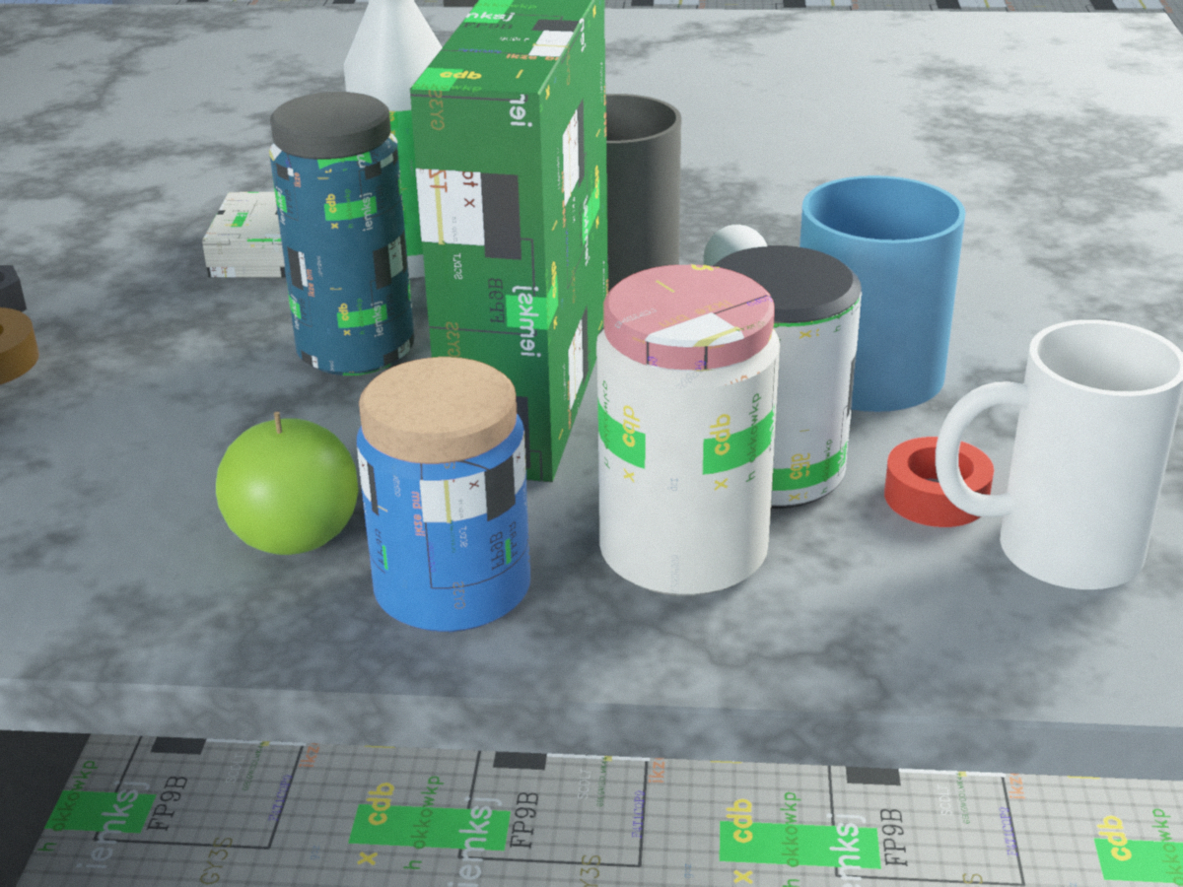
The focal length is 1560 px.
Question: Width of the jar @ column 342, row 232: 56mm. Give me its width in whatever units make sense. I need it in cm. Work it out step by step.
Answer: Real size = 5.6 cm (as stated)
Answer: 5.6 cm
